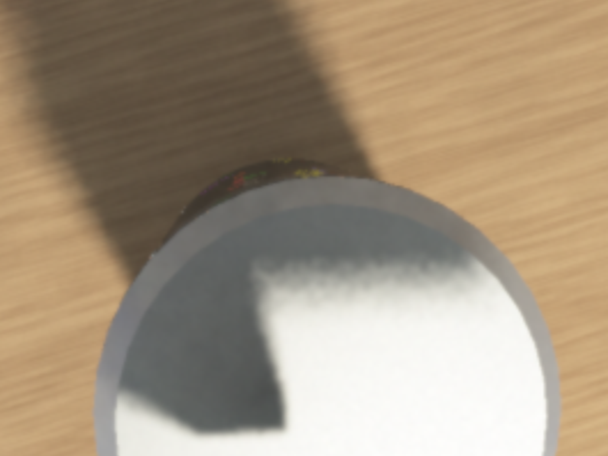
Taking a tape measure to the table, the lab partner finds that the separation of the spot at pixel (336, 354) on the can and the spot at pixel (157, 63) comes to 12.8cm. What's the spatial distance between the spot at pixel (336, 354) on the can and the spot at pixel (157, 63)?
12.8cm
